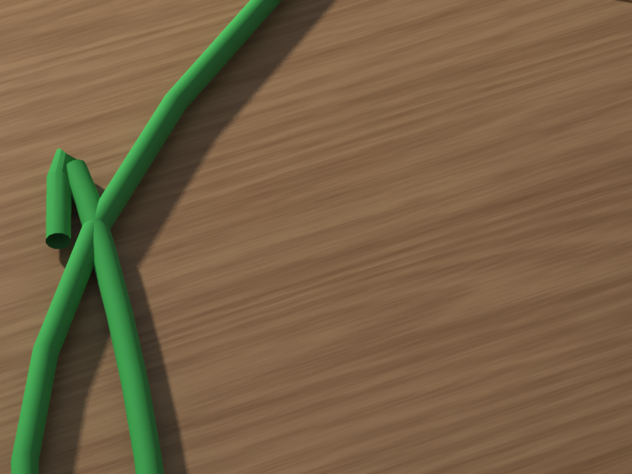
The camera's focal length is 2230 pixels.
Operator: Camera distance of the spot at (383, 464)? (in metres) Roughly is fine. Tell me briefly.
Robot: Maybe 0.46 metres.
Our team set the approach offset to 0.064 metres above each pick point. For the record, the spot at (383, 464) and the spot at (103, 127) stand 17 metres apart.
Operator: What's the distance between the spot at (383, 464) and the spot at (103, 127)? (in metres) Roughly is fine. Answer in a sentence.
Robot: 17 metres can't be right. It looks like about 0.12 metres.
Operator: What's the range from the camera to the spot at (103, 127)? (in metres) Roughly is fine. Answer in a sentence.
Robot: The spot at (103, 127) sits about 0.52 metres away.
